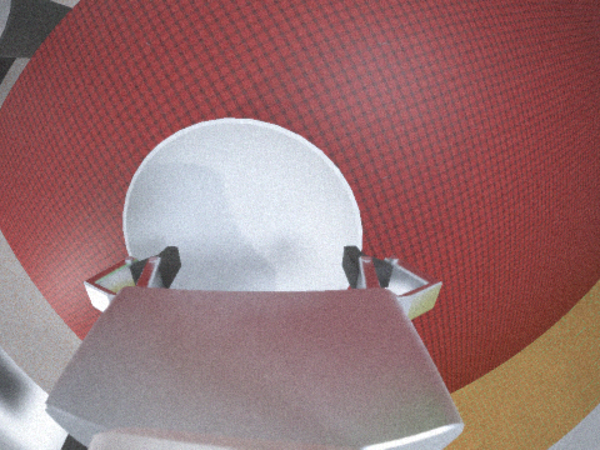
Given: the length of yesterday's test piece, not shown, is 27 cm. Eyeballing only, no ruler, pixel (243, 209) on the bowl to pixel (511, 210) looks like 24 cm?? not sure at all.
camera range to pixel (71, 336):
135 cm
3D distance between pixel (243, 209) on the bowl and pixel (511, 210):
29 cm
